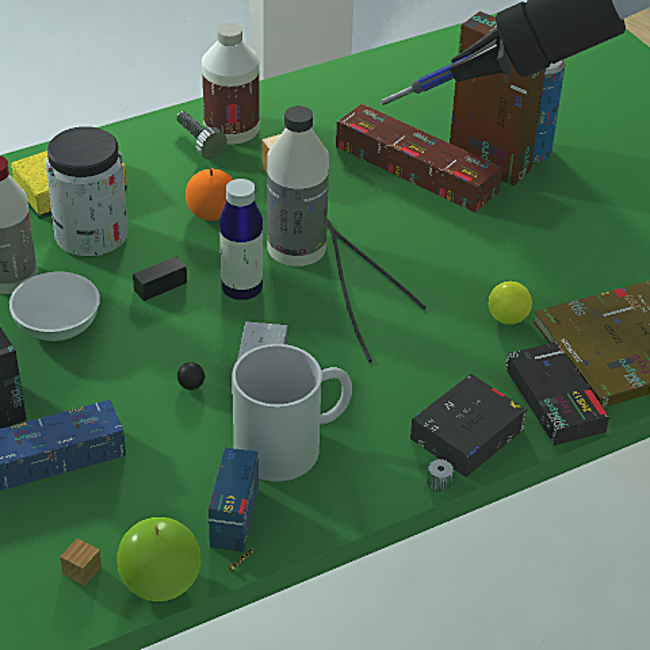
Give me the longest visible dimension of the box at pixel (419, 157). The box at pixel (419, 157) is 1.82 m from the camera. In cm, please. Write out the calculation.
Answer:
Depth = 182.0 cm (your figure)
Edge pixels: (340, 119), (496, 193)
Span in pixels = sqrt((496 - 340)^2 + (193 - 119)^2) = 173 px
Focal length ≈ 1530 px
Physical span = depth * span in pixels / focal length = 182.0 * 173 / 1530 = 20.6 cm
